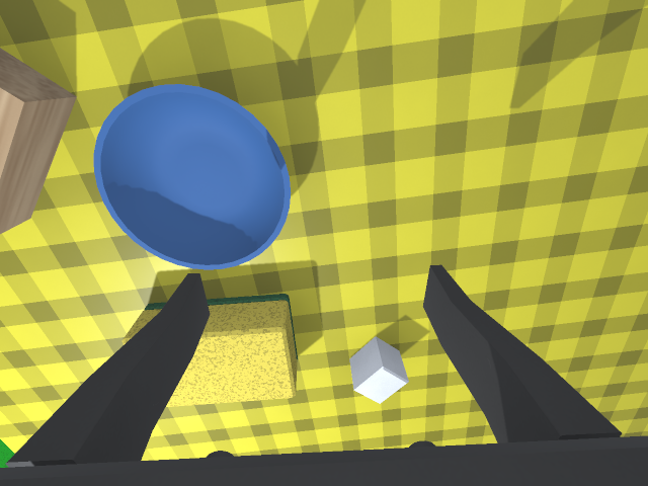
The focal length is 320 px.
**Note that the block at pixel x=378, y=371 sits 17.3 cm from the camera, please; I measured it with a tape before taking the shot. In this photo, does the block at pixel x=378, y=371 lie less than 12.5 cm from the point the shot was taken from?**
no

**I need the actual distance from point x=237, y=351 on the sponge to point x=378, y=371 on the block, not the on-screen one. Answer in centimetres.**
7.5 cm

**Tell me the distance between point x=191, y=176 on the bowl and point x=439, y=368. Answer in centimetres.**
18.5 cm

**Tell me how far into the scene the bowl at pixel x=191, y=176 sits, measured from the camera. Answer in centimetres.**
Depth: 14 cm.

